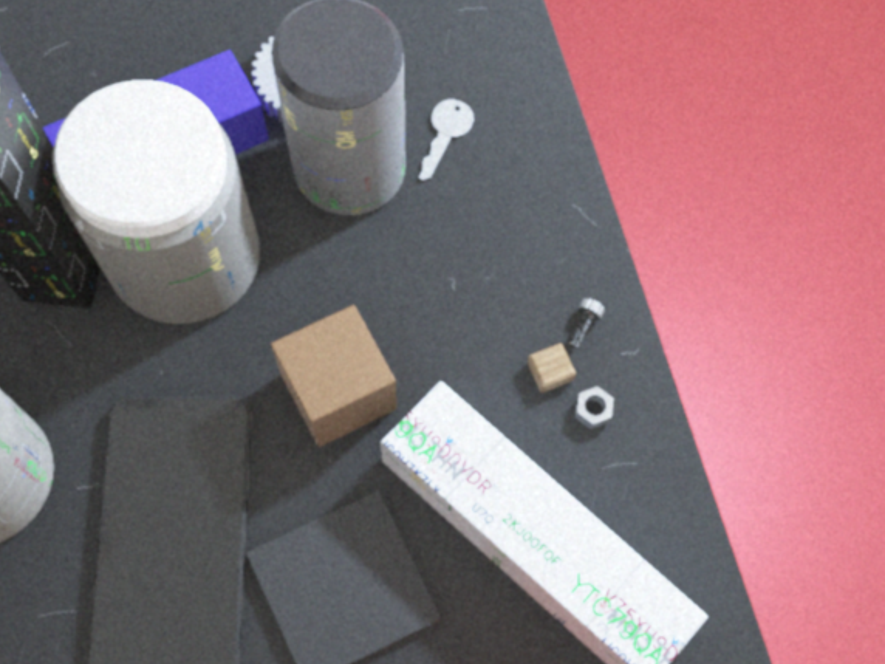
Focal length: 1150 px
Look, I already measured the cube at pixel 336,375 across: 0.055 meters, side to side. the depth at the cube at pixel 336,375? ~0.655 meters
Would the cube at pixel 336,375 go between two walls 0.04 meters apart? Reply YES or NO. NO
